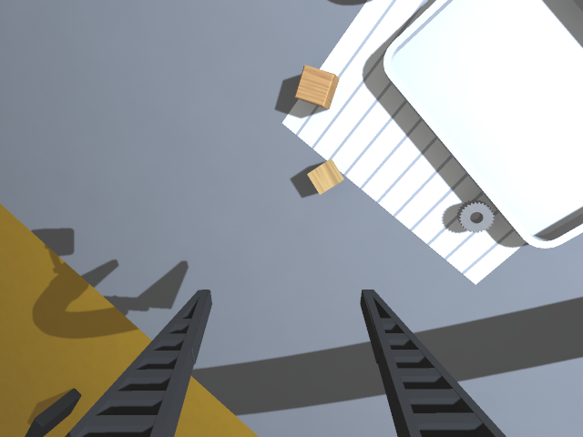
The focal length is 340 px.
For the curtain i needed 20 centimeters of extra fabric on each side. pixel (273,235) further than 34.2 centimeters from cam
Yes.
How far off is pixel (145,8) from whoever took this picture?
Along the camera's viewing axis, pixel (145,8) is 40.4 centimeters out.
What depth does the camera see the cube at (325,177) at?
The distance between the lens and the cube at (325,177) is 35.7 centimeters.
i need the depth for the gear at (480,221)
In camera coordinates, the gear at (480,221) has a depth of 33.4 centimeters.
